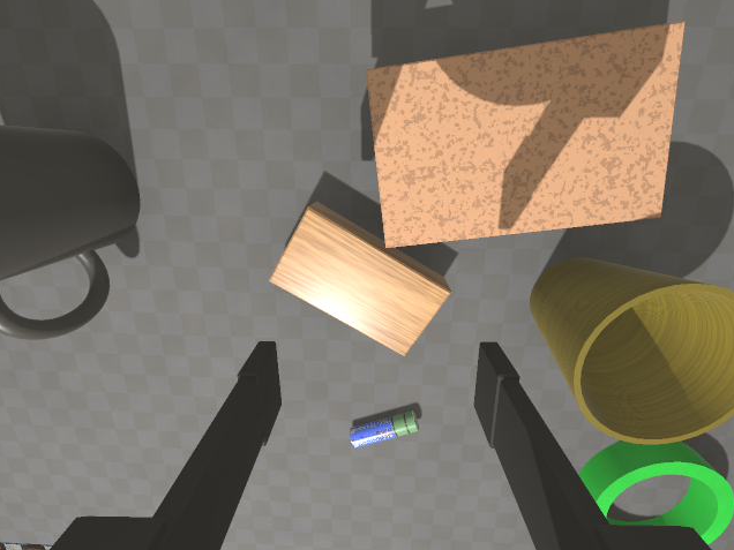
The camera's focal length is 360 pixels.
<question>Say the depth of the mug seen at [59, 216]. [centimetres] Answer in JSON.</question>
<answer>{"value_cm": 17}</answer>
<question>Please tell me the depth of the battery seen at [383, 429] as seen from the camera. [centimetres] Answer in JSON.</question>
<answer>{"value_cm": 26}</answer>
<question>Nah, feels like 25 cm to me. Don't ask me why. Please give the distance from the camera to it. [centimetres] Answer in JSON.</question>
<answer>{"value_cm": 26}</answer>
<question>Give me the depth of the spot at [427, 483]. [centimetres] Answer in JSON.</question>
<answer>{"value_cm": 29}</answer>
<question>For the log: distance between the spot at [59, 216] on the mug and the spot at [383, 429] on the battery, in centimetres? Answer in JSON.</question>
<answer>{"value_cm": 23}</answer>
